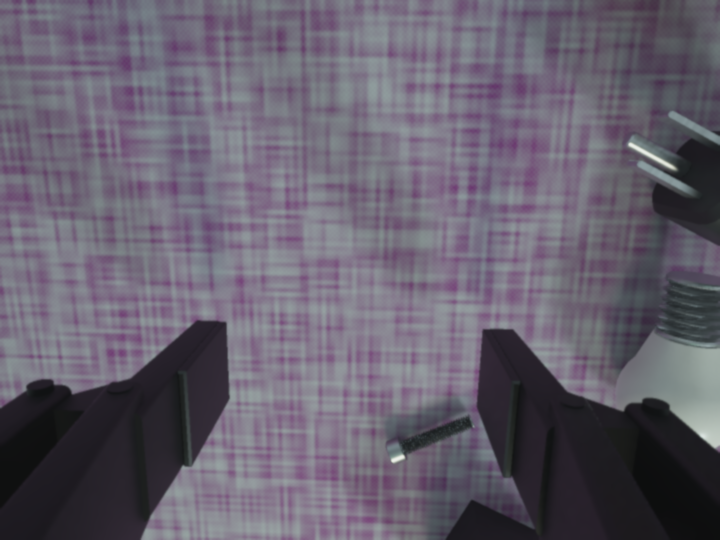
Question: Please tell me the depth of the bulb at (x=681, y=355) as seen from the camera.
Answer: 142 mm

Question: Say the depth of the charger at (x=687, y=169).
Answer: 139 mm

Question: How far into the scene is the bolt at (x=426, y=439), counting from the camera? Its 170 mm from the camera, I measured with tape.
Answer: 170 mm

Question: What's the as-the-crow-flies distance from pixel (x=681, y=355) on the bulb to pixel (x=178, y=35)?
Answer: 161 mm

